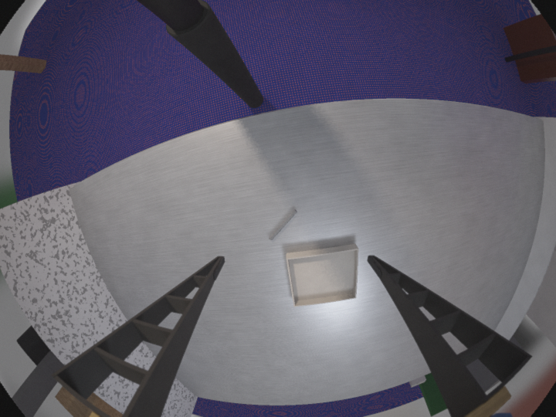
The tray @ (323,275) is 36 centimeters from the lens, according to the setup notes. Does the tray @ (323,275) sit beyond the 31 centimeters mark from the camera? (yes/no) yes
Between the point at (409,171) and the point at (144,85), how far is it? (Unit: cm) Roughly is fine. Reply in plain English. Straight line: 141 centimeters.
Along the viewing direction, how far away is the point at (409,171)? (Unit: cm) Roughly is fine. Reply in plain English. The depth is 30 centimeters.
